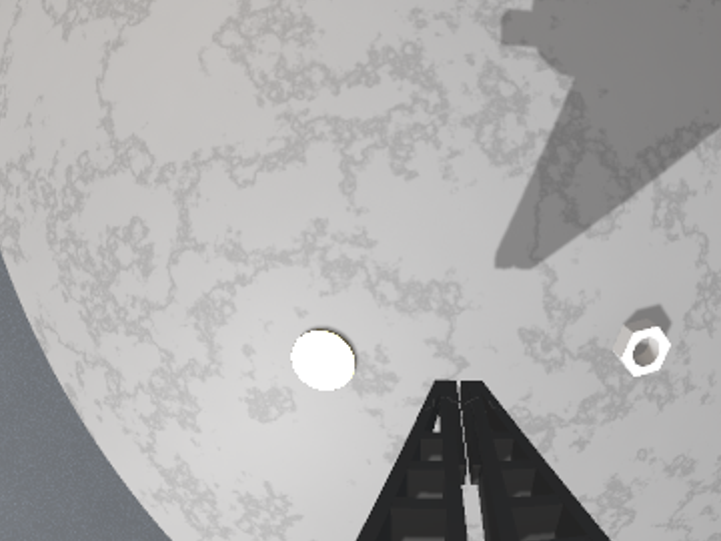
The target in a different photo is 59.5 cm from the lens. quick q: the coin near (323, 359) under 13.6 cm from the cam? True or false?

False.

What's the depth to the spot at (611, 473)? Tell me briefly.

16.4 cm.

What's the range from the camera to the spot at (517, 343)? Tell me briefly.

15.8 cm from the camera.

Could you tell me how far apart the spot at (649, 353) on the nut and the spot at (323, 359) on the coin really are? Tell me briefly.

Close to 13.1 cm.

